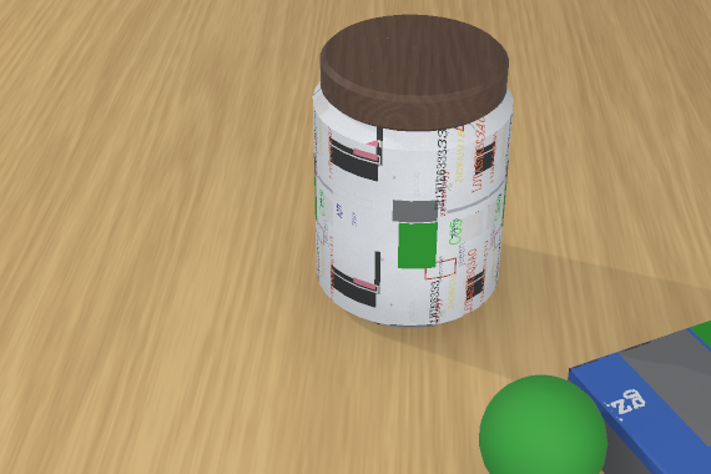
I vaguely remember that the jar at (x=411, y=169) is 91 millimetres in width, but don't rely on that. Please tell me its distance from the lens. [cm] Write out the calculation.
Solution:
Real size ≈ 7.5 cm
Opposite edges: (314, 171), (507, 171)
Size in pixels = 507 - 314 = 193 px
Focal length ≈ 1120 px
Depth = focal length × real size / size in pixels = 1120 × 7.5 / 193 = 43.5 cm
